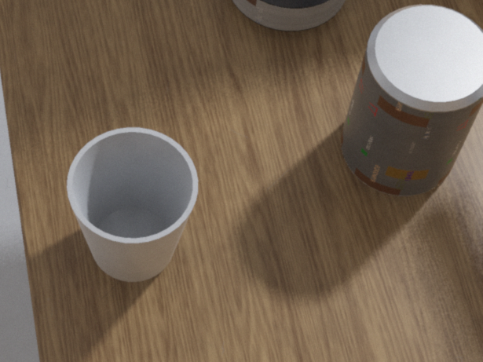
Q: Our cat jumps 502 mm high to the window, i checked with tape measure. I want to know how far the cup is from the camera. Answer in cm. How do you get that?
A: Real span ~ 7.3 cm
Edges: (67, 175), (184, 225)
Span in the image = sqrt((184 - 67)**2 + (225 - 175)**2) = 127 px
Focal length ~ 1230 px
Depth = focal length * real span / span in the image = 1230 * 7.3 / 127 = 70.7 cm
